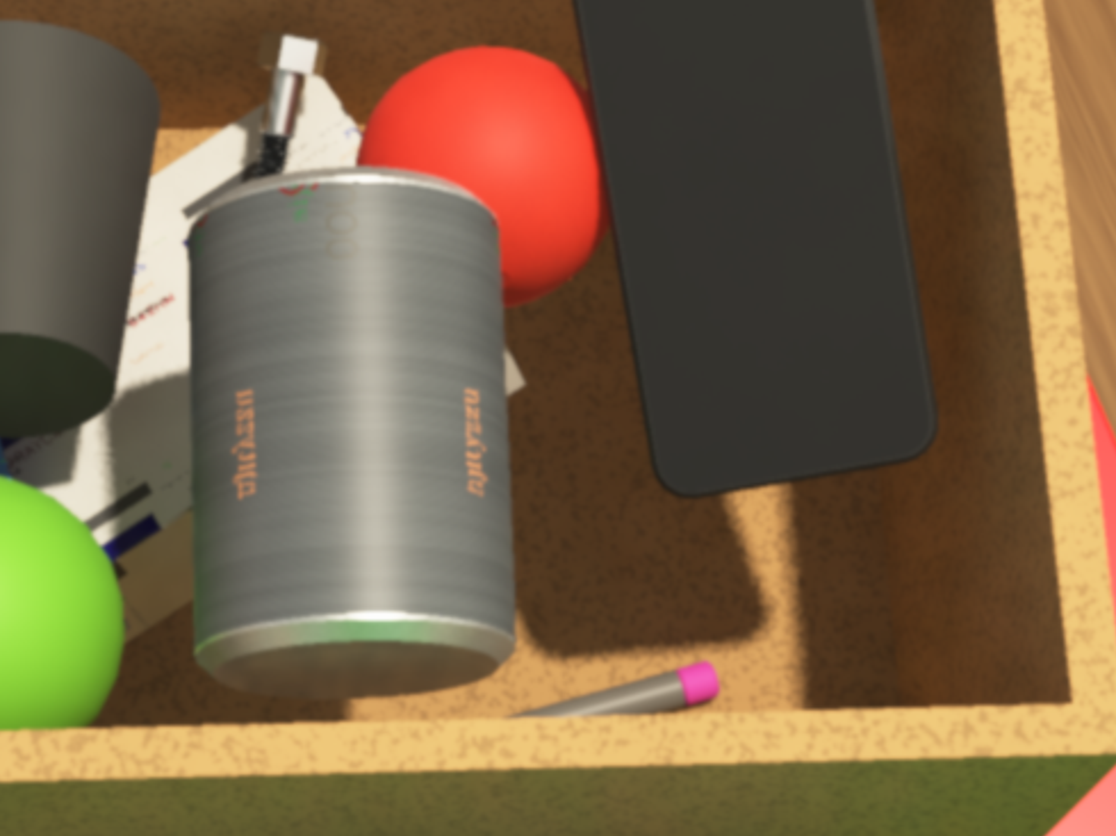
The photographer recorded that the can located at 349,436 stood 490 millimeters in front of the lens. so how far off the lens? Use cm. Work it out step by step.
Distance = 49.0 cm, as given
No estimate is needed, so the answer is 49.0 cm.
